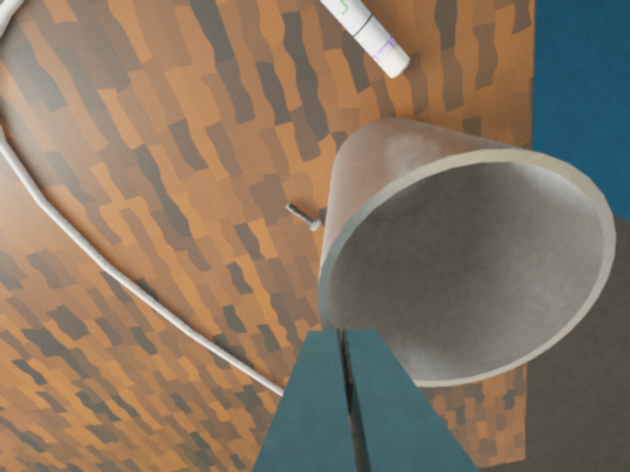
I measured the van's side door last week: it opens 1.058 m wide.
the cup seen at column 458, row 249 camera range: 0.16 m.
